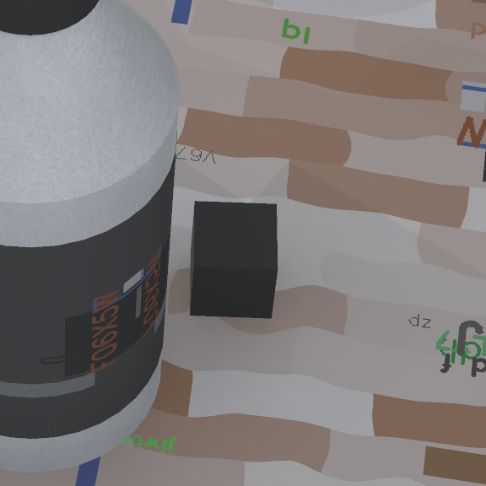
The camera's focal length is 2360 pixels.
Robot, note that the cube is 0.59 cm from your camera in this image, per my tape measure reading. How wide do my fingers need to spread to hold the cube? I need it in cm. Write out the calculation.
0.59 cm can't be right, so I'll go by the picture.
Distance from the camera ≈ 58.5 cm
Edges: (191, 258), (277, 261)
Apparent size = √((277 − 191)² + (261 − 258)²) = 86 px
Physical size = distance from the camera × apparent size / focal length = 58.5 × 86 / 2360 = 2.1 cm
